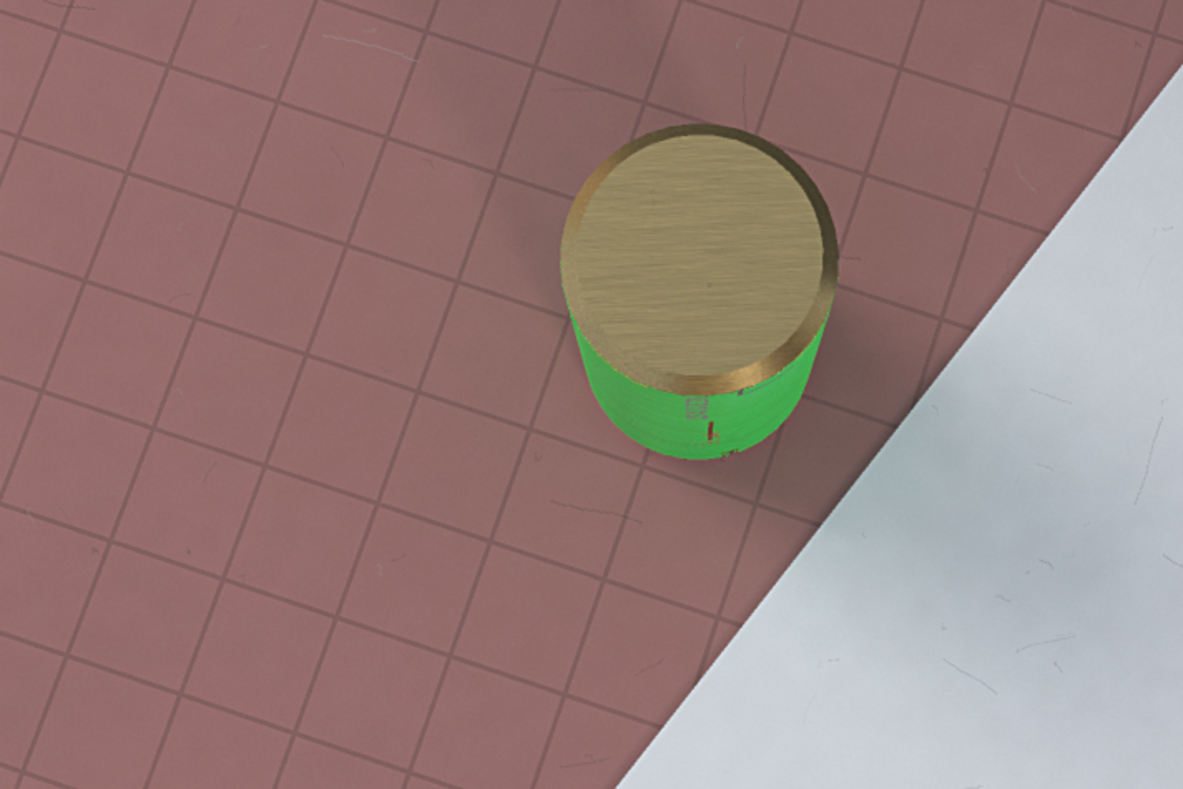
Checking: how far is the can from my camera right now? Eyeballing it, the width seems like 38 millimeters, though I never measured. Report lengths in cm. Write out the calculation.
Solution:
Actual span ≈ 6.5 cm
Endpoints: (573, 326), (837, 252)
Span in the image = √((837 − 573)² + (326 − 252)²) = 274 px
Focal length ≈ 2130 px
Depth = focal length × actual span ÷ span in the image = 2130 × 6.5 ÷ 274 = 50.5 cm
